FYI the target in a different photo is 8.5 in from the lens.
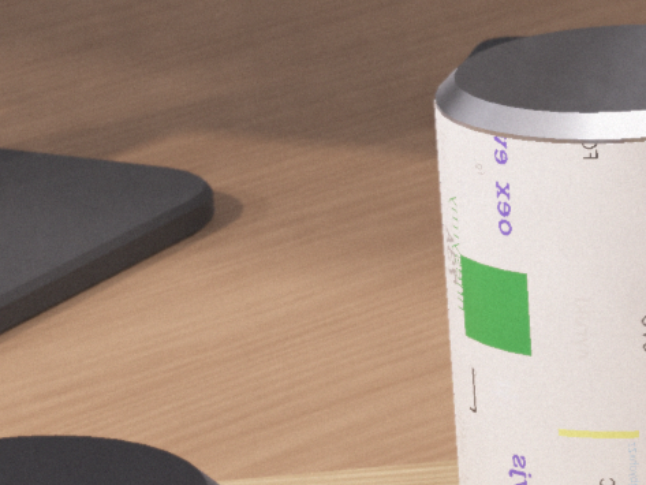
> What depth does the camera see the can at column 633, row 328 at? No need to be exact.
Roughly 33 in
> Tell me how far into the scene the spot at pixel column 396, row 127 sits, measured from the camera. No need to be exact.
Roughly 49 in
